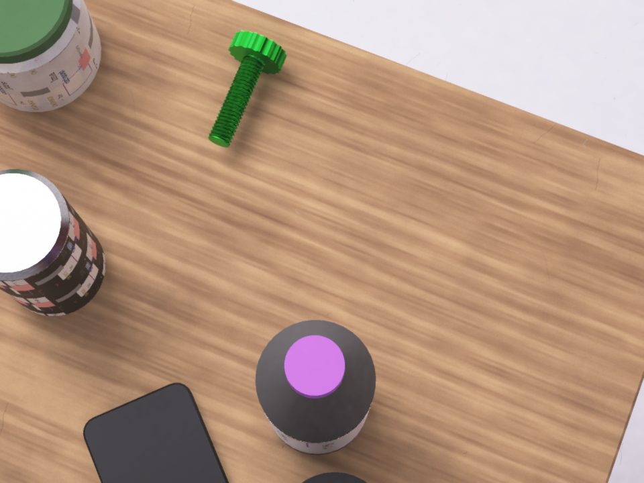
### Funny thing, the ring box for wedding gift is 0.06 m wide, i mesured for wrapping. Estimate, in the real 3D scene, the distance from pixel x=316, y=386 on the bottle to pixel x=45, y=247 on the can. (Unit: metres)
Just about 0.187 m.

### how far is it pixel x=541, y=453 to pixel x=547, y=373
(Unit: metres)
Just about 0.052 m.

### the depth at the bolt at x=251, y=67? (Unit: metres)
About 0.791 m from the camera.

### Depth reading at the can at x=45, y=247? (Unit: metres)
Around 0.662 m.

